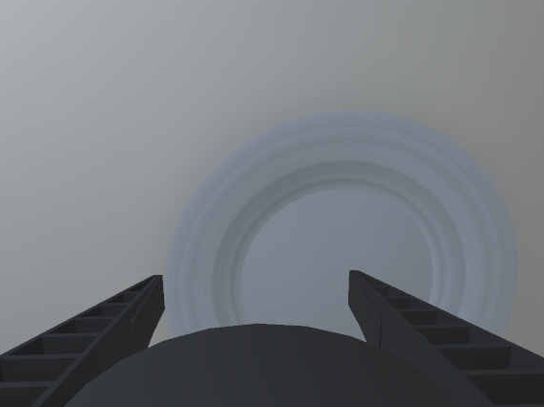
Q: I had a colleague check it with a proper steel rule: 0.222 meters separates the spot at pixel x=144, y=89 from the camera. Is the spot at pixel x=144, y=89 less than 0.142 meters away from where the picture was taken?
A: no
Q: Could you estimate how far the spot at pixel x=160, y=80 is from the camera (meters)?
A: 0.222
